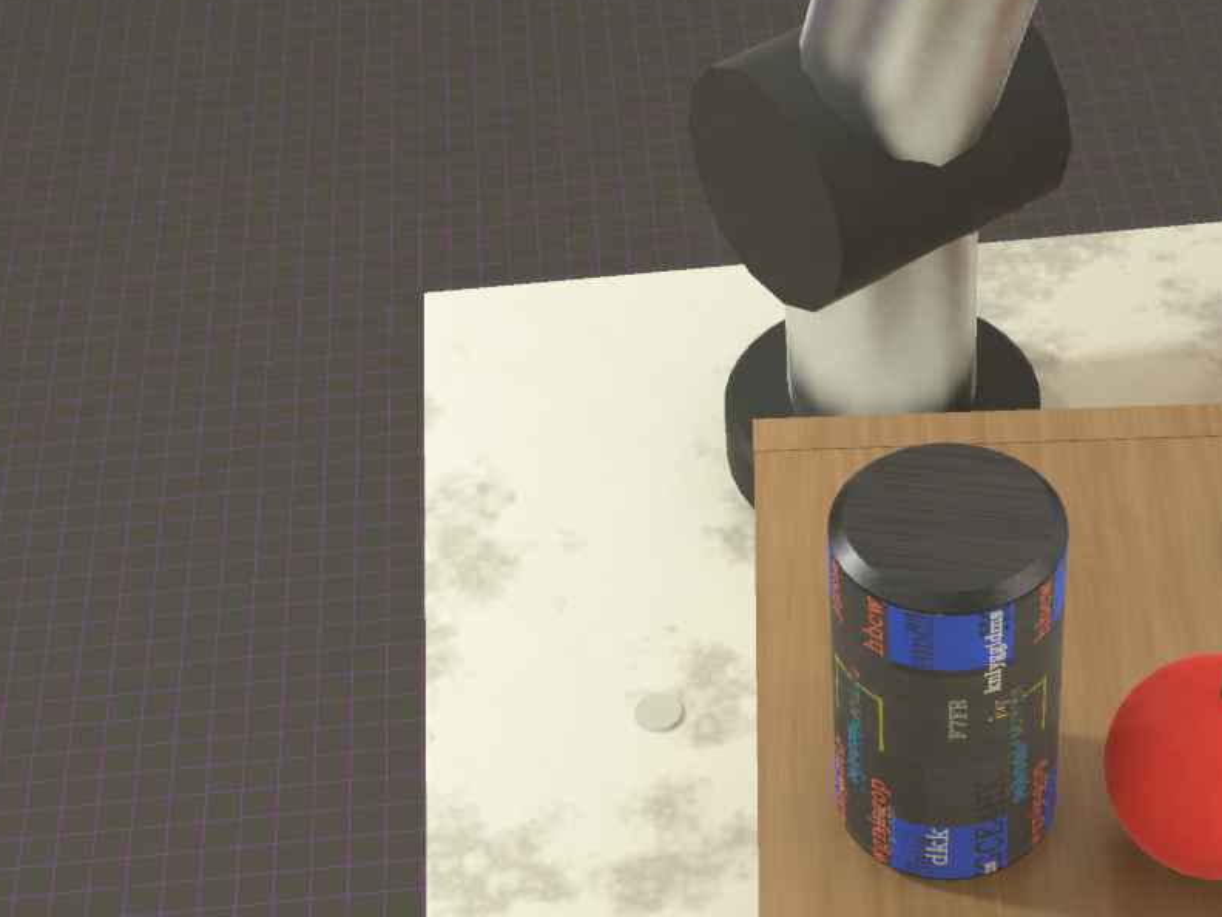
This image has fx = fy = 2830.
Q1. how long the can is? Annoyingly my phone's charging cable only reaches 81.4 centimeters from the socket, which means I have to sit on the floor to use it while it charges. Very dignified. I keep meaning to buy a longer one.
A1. 13.2 centimeters

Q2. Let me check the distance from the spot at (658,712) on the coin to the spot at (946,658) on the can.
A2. 38.3 centimeters

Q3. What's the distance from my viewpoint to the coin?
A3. 113.4 centimeters

